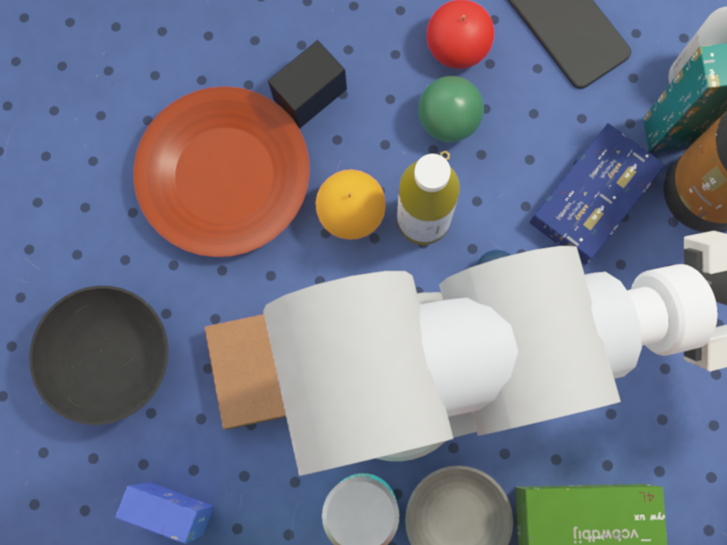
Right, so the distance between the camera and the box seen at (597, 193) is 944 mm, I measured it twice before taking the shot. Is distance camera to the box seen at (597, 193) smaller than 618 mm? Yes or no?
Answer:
No
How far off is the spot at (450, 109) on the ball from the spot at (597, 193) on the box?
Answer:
I get 169 mm.
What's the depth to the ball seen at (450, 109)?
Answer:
The depth is 930 mm.
